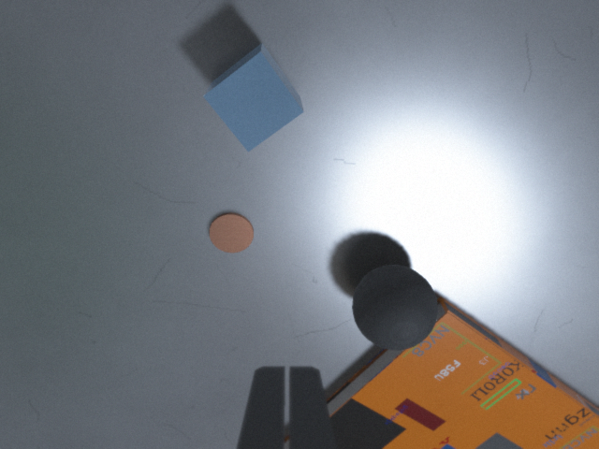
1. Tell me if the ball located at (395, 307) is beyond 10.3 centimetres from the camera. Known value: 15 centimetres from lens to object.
Yes.
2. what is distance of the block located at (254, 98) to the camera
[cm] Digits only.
12.5
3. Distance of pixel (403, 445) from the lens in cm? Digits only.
20.6
